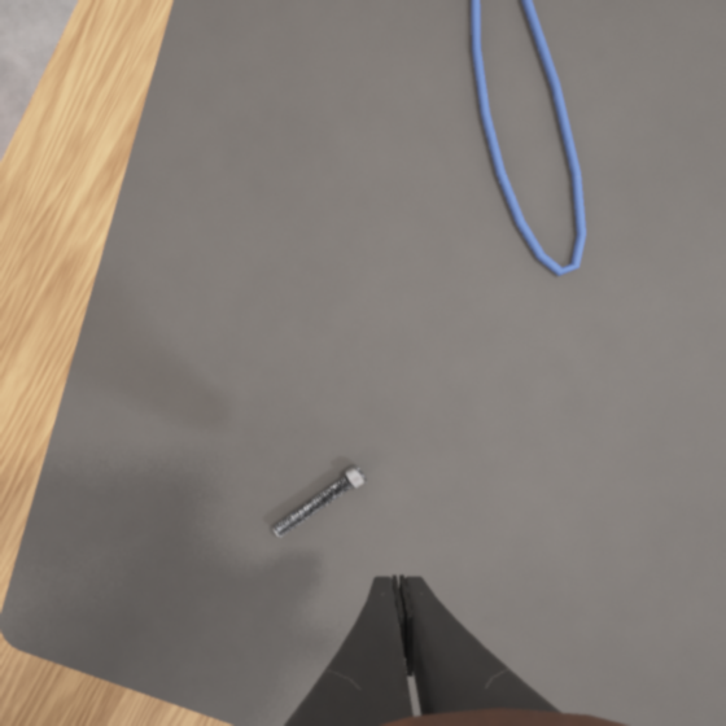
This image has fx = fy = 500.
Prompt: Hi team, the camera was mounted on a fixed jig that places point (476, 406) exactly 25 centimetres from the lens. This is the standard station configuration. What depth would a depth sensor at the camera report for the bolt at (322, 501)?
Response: 24.7 centimetres.

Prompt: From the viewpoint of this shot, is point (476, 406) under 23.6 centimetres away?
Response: No.

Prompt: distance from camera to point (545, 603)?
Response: 25.3 centimetres.

